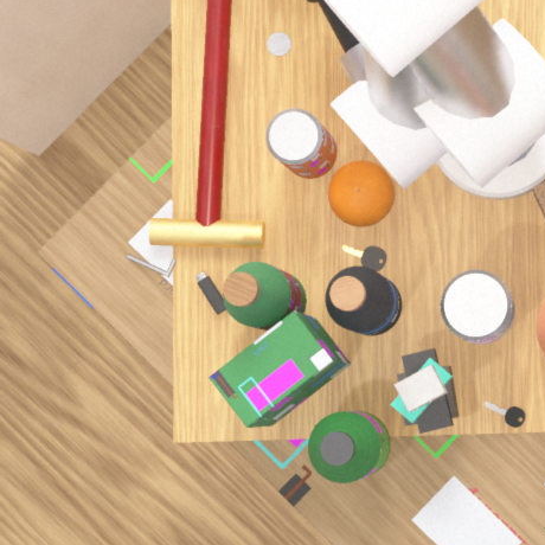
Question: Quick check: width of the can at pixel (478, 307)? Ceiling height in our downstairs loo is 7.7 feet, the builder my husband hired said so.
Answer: Approximately 0.2 feet.

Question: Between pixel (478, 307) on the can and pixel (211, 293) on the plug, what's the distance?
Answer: Approximately 0.9 feet.

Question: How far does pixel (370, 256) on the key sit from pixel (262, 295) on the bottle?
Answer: Approximately 0.7 feet.

